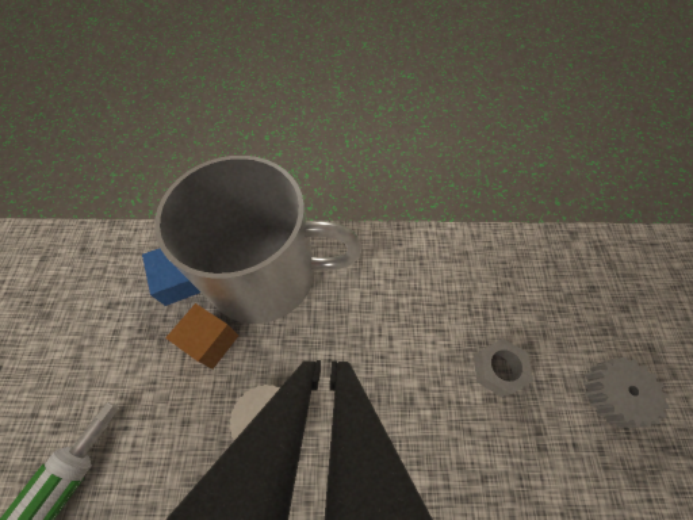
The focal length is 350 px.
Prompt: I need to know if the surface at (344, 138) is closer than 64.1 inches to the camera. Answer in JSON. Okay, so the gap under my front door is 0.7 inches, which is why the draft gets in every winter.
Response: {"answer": true}

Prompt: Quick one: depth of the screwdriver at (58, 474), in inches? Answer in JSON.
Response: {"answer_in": 8.1}

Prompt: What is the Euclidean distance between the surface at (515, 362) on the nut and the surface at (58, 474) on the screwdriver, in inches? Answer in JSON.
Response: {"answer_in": 11.6}

